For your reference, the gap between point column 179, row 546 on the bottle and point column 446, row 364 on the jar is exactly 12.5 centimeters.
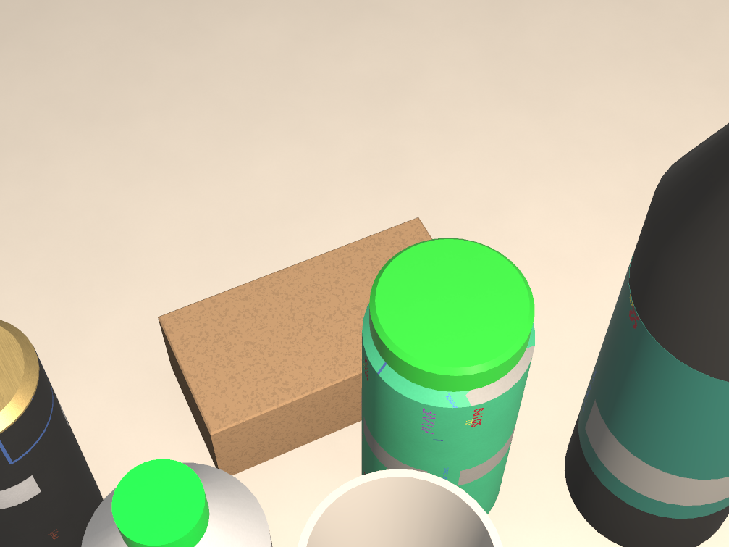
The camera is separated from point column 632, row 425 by 50.1 centimeters.
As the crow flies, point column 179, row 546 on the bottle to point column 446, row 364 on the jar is 12.5 centimeters.
